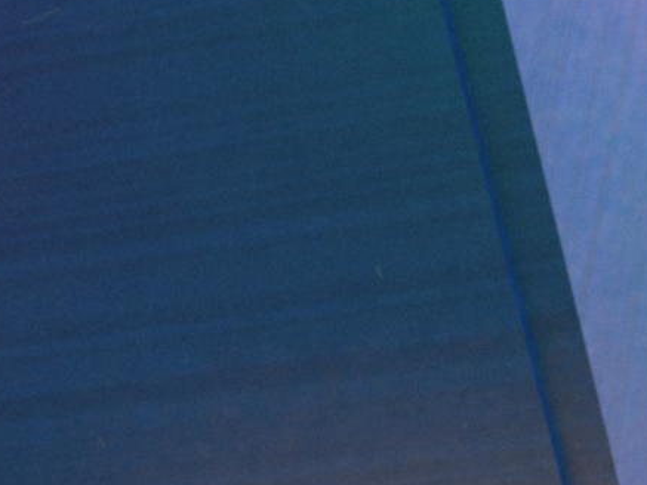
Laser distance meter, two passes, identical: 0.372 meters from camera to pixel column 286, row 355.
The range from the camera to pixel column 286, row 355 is 0.372 meters.
